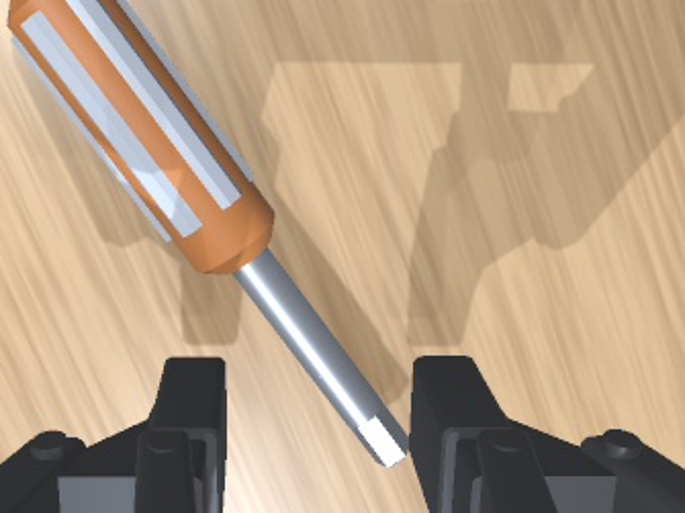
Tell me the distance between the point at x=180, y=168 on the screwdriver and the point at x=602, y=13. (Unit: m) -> It comes to 0.075 m.
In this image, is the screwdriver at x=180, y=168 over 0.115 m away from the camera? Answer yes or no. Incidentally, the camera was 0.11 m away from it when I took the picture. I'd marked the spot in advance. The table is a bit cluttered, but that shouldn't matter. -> no
